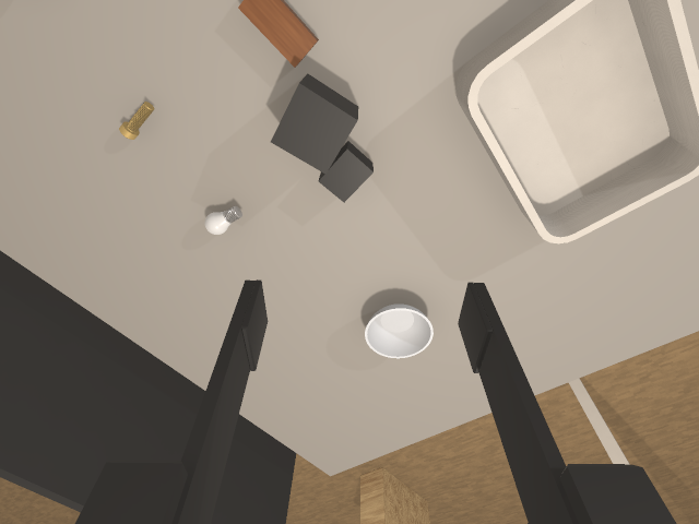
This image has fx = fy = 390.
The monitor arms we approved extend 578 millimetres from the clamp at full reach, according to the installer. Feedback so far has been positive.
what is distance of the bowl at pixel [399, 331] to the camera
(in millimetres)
500 millimetres
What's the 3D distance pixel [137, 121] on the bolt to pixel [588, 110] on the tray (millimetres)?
412 millimetres
